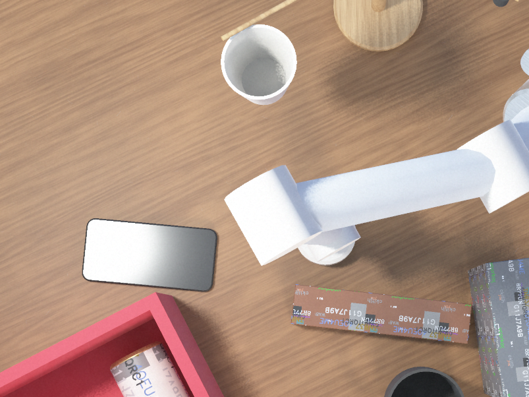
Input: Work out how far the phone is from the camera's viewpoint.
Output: I'd estimate 1.77 m.
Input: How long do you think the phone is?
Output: 0.15 m or so.
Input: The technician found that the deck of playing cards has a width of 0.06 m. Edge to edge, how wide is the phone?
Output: Something like 0.07 m.
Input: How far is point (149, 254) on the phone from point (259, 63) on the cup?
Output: That's roughly 0.31 m.
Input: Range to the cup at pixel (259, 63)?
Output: Looks like 1.58 m.
